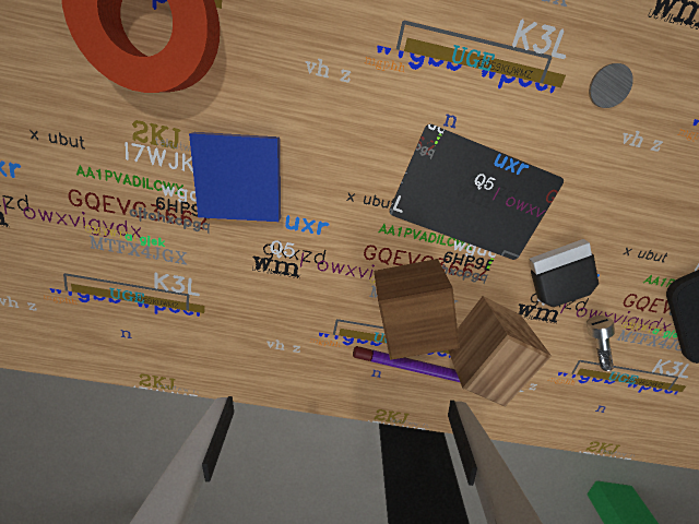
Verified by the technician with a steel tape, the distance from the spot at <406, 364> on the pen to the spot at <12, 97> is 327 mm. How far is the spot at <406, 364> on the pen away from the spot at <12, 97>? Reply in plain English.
It's 327 mm, as stated.
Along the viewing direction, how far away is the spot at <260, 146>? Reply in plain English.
It's 247 mm away.
